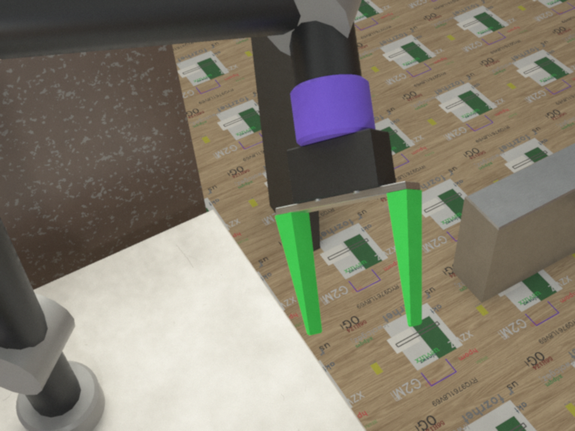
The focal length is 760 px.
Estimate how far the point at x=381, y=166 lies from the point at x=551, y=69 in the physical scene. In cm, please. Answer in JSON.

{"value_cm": 221.1}

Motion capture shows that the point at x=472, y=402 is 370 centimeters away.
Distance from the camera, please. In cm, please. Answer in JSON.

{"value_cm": 370}

